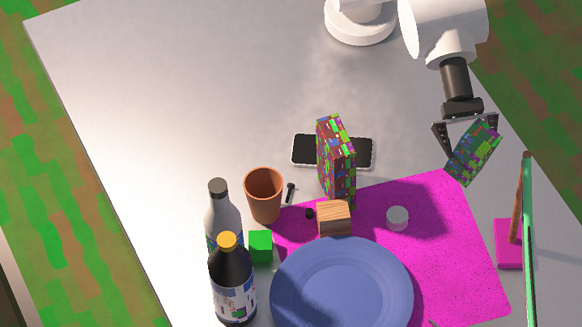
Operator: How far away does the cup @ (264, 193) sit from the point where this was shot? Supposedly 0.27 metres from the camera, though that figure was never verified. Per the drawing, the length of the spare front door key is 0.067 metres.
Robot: About 2.38 metres from the camera.
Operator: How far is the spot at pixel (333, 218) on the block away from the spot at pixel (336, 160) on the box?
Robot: Straight line: 0.11 metres.
